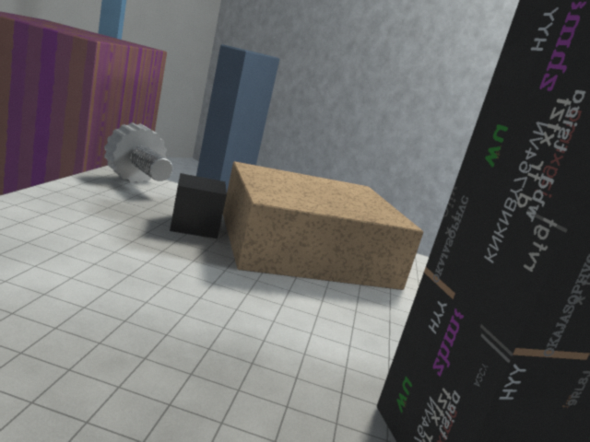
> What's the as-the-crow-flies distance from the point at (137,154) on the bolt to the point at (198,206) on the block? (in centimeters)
~10.2 centimetres
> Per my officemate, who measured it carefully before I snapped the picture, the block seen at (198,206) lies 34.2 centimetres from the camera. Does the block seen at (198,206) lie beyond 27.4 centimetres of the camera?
yes
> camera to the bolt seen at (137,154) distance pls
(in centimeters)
~40.8 centimetres
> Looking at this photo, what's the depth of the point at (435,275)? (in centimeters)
~18.7 centimetres
